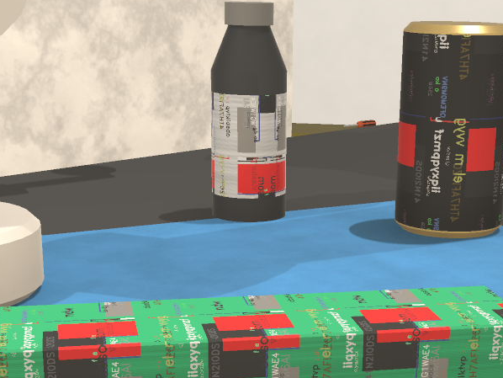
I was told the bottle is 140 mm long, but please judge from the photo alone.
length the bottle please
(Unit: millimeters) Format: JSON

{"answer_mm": 131}

